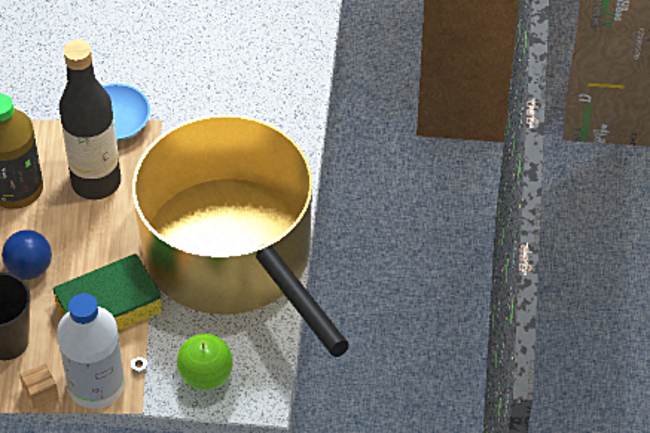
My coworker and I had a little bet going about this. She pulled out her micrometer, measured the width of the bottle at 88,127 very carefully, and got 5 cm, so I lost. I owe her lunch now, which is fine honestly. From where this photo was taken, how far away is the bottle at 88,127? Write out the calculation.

Real size = 5.0 cm, as given
Edge pixels: (61, 123), (112, 116)
Size in the image = √((112 − 61)² + (123 − 116)²) = 51 px
Focal length ≈ 2040 px
Distance = focal length × real size ÷ size in the image = 2040 × 5.0 ÷ 51 = 200.0 cm
